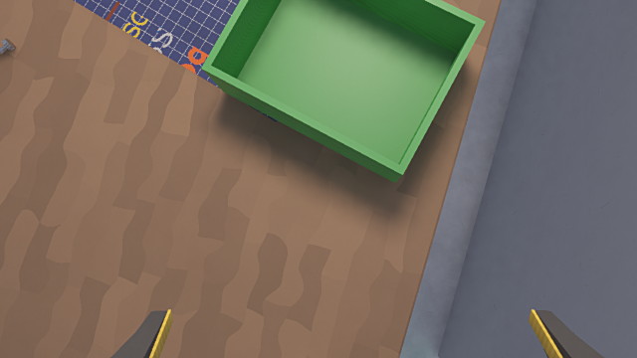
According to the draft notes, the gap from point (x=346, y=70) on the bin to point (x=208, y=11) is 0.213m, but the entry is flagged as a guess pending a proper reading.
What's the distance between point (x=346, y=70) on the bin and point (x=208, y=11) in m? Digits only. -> 0.142
